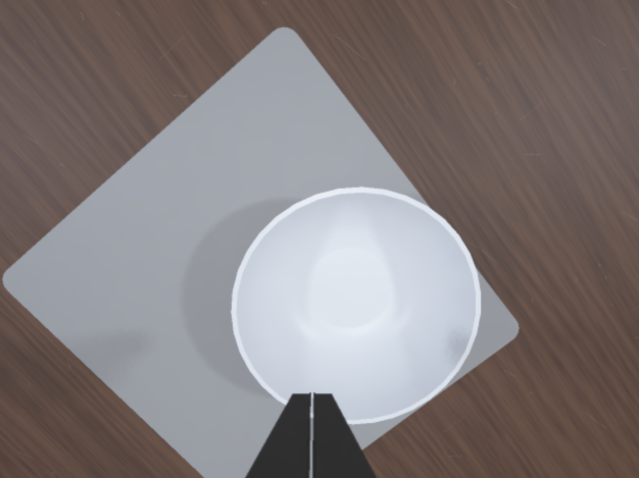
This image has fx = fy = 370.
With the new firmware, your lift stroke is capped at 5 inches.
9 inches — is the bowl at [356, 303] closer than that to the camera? No.
